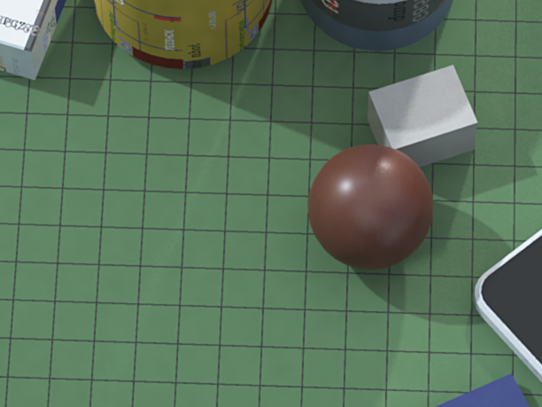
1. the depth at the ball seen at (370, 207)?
about 119.2 cm
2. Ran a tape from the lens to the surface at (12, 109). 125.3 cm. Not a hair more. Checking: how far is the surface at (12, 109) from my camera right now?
125.3 cm
